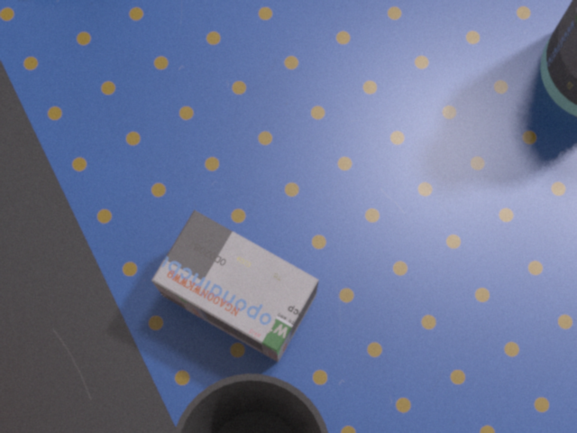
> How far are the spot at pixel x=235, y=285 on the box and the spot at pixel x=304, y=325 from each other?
around 6.6 centimeters
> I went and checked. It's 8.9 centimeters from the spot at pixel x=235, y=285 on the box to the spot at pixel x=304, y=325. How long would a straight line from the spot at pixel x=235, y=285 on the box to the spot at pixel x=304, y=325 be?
8.9 centimeters
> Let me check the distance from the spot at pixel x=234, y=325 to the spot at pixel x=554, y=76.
around 29.6 centimeters
